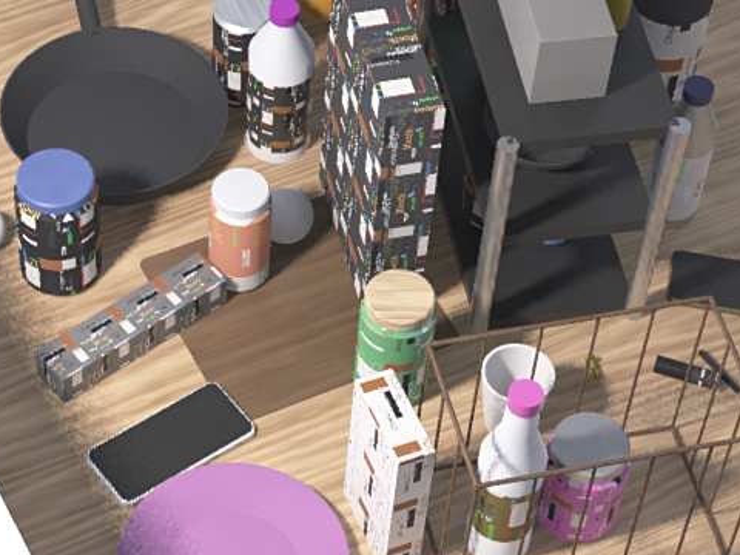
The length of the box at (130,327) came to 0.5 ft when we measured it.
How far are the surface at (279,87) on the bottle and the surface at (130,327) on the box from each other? approx. 0.7 ft
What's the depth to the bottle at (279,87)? approx. 5.7 ft
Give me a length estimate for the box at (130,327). 0.5 ft
